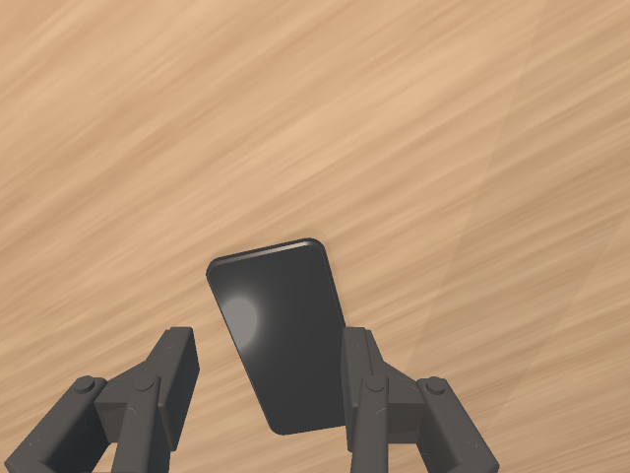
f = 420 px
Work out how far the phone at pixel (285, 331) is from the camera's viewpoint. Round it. The phone at pixel (285, 331) sits about 27 cm away.
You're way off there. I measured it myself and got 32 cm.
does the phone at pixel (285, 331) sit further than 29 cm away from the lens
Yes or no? Yes
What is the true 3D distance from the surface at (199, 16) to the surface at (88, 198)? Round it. It comes to 14 cm.
